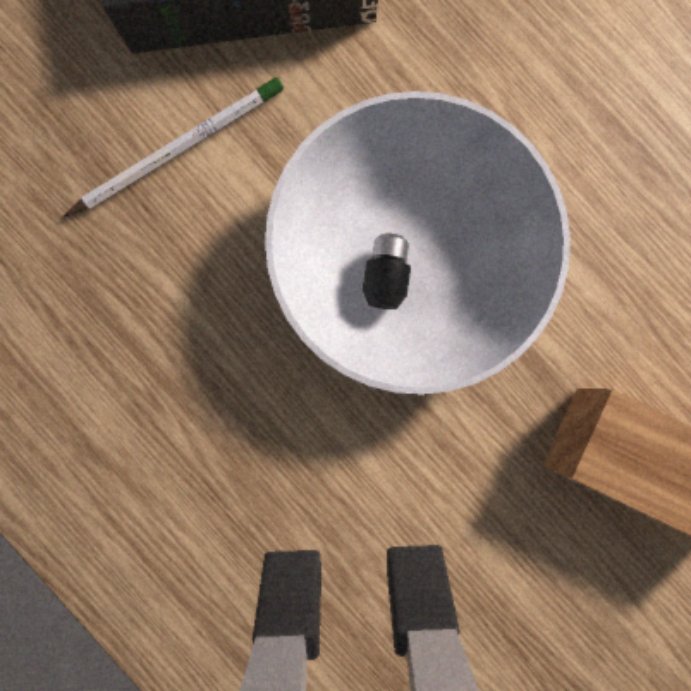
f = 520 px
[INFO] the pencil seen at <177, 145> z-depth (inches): 10.8
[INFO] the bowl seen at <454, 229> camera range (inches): 10.7
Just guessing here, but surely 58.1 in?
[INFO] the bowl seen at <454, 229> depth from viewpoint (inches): 10.7
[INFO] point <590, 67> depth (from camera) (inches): 11.2
